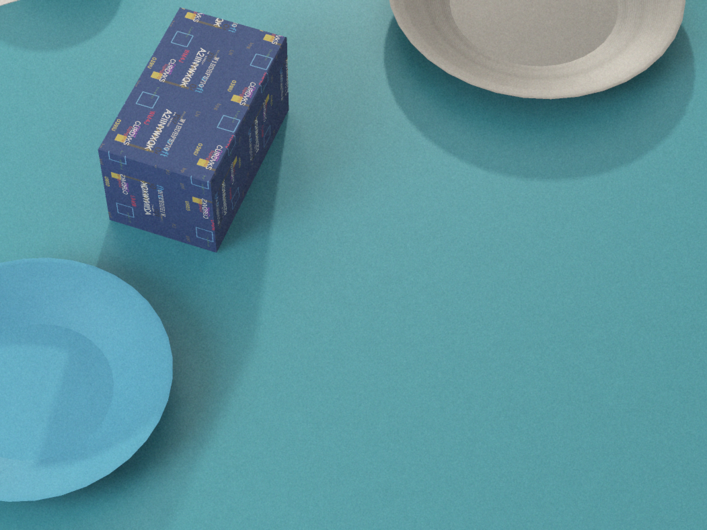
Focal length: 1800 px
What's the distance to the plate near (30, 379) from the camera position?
1082 mm.
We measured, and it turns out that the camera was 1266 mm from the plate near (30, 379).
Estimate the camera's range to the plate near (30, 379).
1266 mm.
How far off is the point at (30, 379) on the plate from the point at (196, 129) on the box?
214 mm.
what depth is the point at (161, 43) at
1342 mm.
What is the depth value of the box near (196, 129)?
1294 mm.
